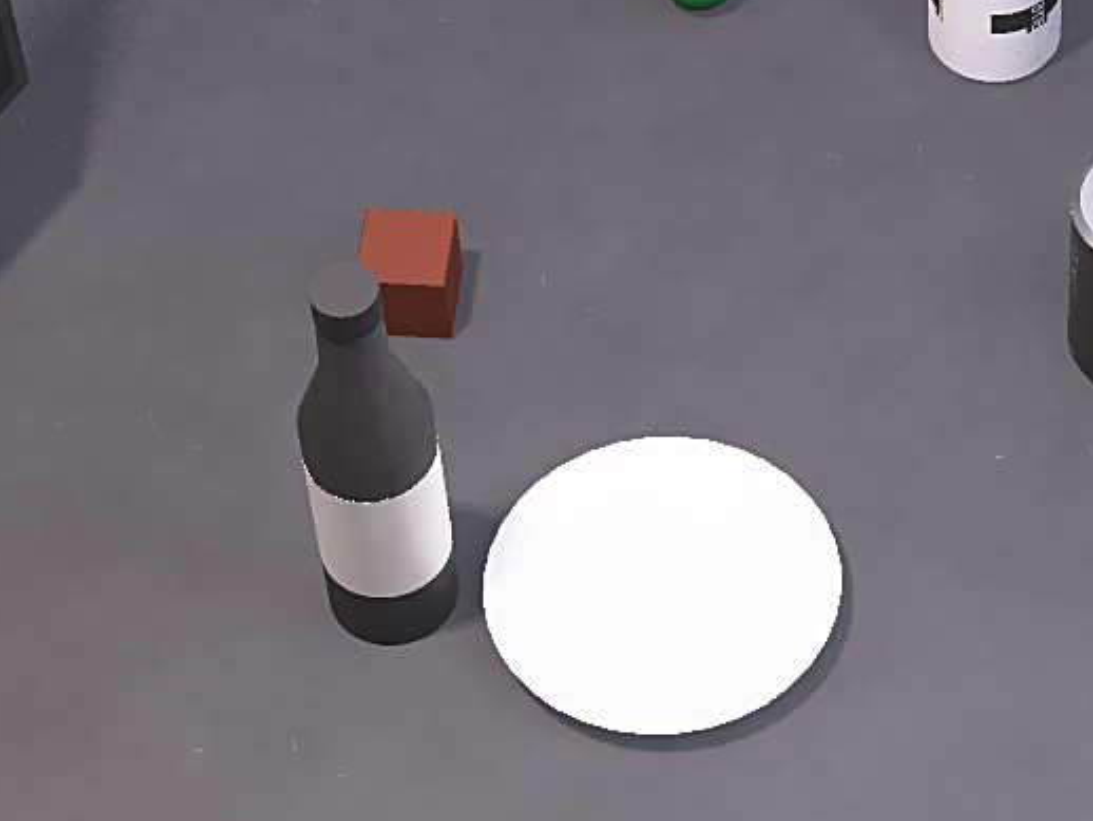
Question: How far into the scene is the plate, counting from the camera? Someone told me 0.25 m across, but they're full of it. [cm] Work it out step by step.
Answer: True size ≈ 16.4 cm
Edges: (484, 585), (840, 585)
Size in pixels = 840 − 484 = 356 px
Focal length ≈ 5090 px
Distance = focal length × true size / size in pixels = 5090 × 16.4 / 356 = 234.5 cm
